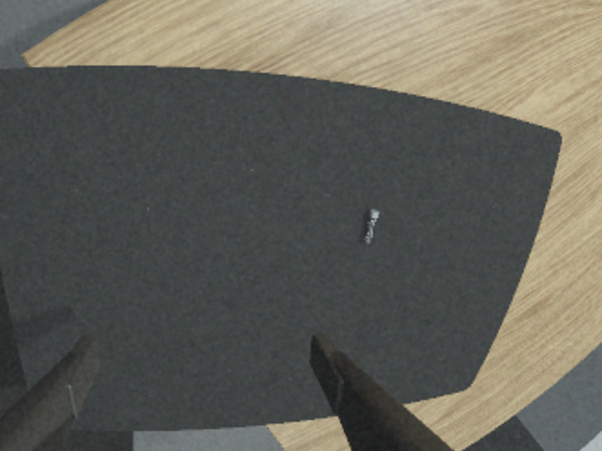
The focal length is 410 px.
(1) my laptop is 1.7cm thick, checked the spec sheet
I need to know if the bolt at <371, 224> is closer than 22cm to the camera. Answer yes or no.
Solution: no
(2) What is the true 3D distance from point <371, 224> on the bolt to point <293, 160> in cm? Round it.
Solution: 8cm
